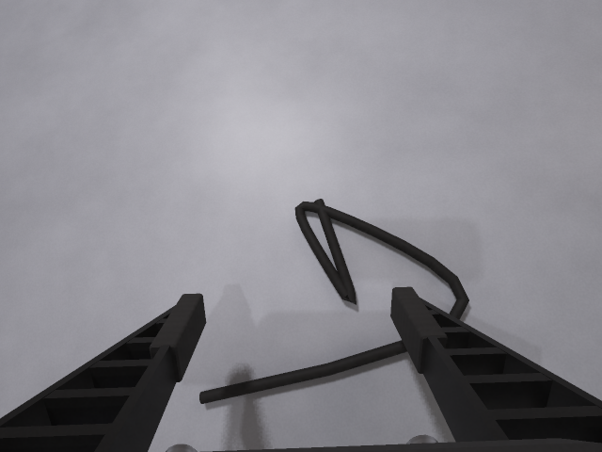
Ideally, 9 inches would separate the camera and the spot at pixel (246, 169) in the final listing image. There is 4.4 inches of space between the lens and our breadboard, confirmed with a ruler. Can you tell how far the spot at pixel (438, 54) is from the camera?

7 inches

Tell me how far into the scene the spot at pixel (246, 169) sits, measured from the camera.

7 inches

